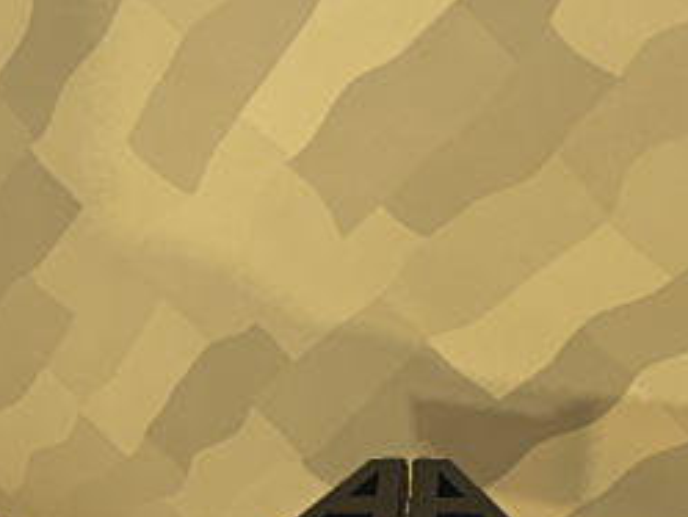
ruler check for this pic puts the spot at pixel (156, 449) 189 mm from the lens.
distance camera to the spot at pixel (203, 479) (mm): 188
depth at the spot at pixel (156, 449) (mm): 189
